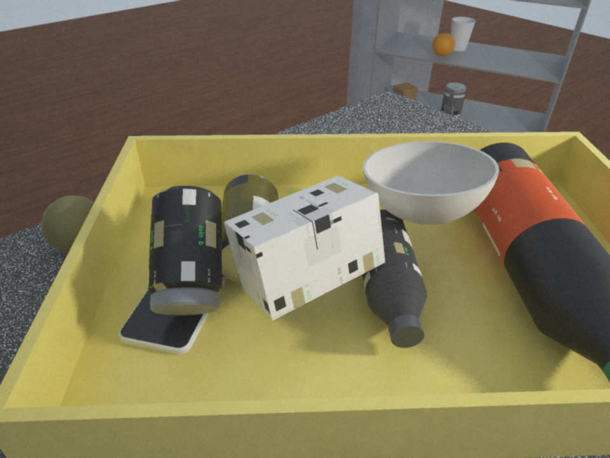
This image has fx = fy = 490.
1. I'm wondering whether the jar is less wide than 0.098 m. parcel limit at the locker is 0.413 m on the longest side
yep
